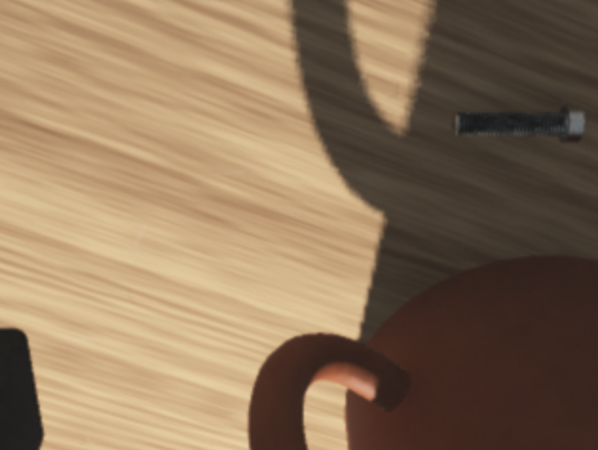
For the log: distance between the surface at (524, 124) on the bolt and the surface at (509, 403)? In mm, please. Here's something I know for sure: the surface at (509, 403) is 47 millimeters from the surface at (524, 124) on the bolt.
47
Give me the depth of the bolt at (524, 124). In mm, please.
155
